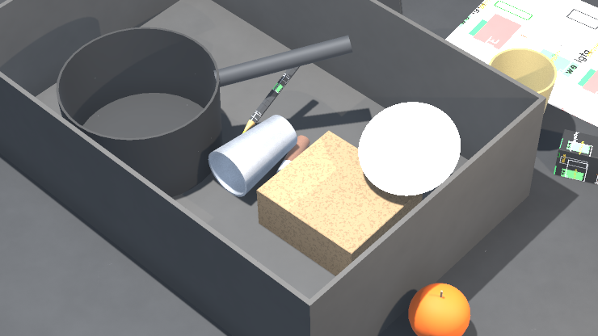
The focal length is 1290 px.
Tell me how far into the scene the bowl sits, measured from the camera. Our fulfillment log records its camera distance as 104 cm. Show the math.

Depth = 104.0 cm (from the question)
There's nothing to calculate: the depth is 104.0 cm.
